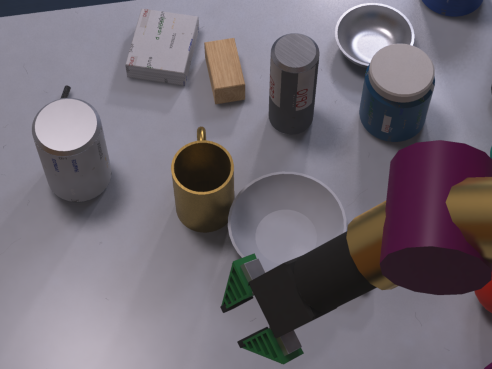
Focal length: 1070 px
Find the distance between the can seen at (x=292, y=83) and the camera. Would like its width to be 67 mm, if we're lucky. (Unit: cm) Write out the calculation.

Physical span ≈ 5.2 cm
Endpoints: (269, 82), (316, 85)
Span in the image = √((316 − 269)² + (85 − 82)²) = 47 px
Distance = focal length × physical span ÷ span in the image = 1070 × 5.2 ÷ 47 = 118.4 cm
